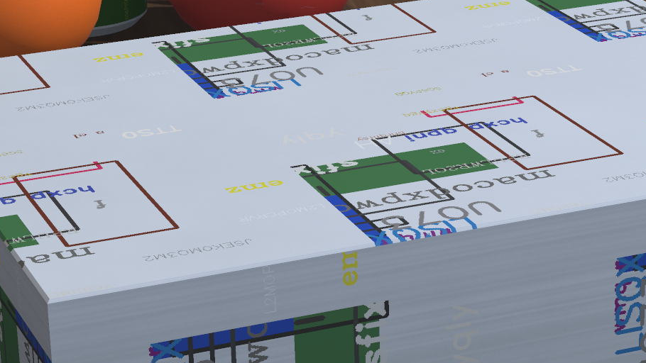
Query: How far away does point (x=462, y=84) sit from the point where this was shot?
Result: around 67.6 centimeters
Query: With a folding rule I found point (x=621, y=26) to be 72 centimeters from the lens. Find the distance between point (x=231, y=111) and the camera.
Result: around 65.5 centimeters
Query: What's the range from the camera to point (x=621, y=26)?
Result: 72 centimeters
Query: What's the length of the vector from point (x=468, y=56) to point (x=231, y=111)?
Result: around 8.2 centimeters
